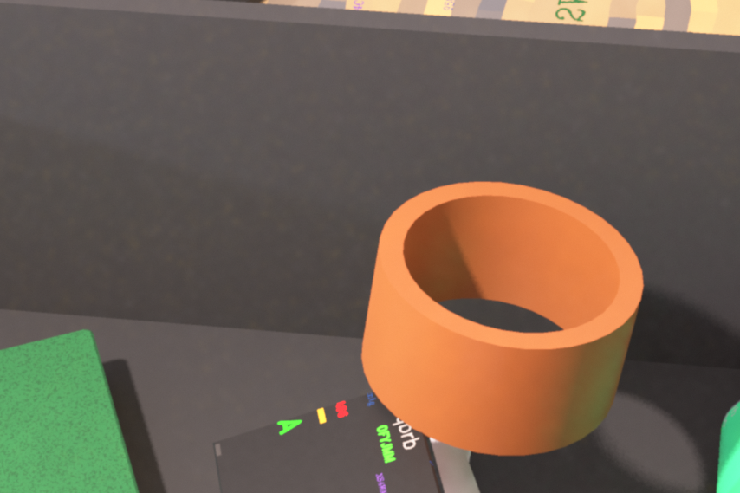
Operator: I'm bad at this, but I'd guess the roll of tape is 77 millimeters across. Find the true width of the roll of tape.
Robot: Roughly 89 millimeters.
